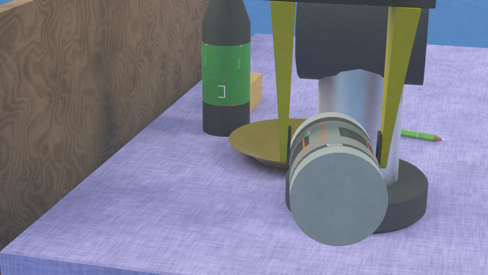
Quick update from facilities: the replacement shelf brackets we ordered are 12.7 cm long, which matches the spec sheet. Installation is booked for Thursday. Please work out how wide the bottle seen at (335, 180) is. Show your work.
Distance from the camera ≈ 50.9 cm
Endpoints: (289, 194), (378, 164)
Apparent span = √((378 − 289)² + (194 − 164)²) = 94 px
Focal length ≈ 890 px
Real span = distance from the camera × apparent span ÷ focal length = 50.9 × 94 ÷ 890 = 5.4 cm
